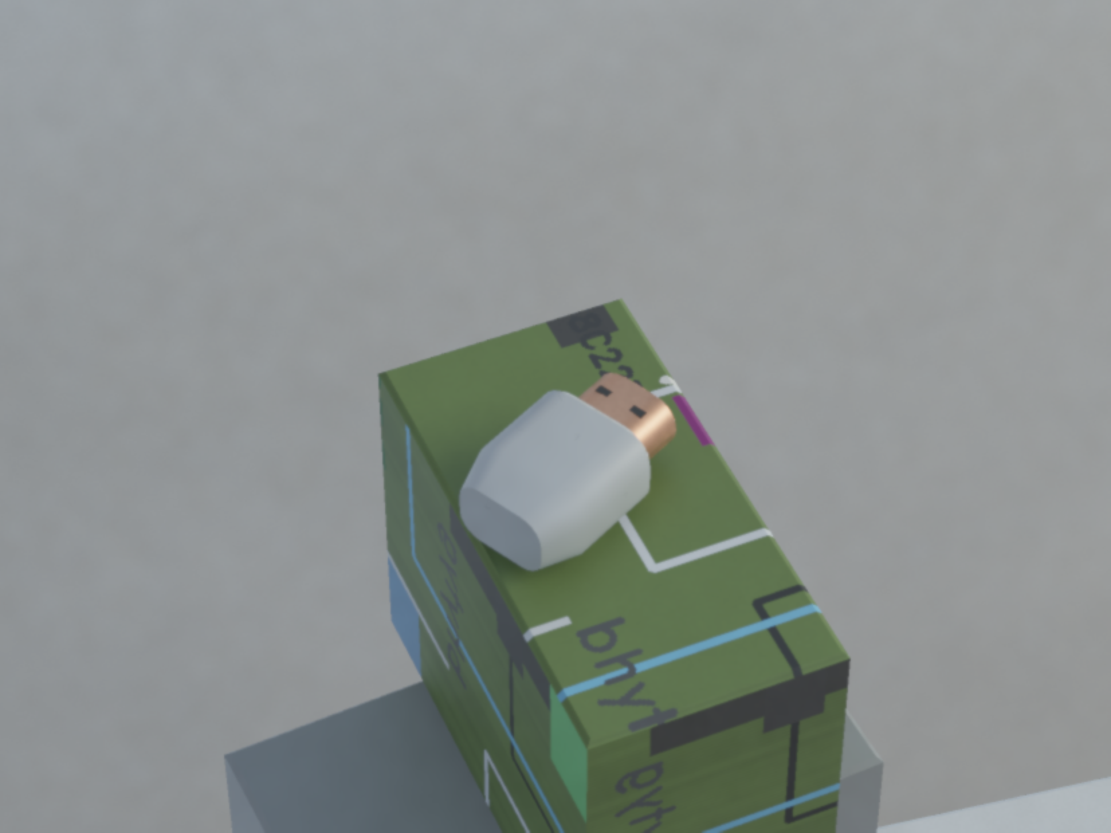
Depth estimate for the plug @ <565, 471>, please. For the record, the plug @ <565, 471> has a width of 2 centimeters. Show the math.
Real size ≈ 2.0 cm (from the question)
Endpoints: (520, 416), (616, 521)
Size in pixels = √((616 - 520)² + (521 - 416)²) = 142 px
Focal length ≈ 3600 px
Distance = focal length · real size / size in pixels = 3600 · 2.0 / 142 = 50.7 cm
